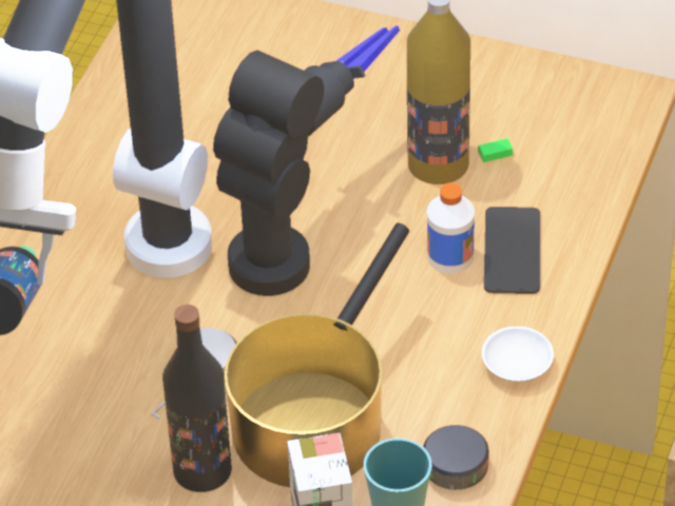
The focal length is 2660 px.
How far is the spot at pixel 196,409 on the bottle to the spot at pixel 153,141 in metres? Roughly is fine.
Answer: 0.4 m
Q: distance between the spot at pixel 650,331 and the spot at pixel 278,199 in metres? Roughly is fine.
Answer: 1 m
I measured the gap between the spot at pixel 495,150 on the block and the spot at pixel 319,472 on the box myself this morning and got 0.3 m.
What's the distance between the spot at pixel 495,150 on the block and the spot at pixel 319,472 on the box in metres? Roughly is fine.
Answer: 0.3 m
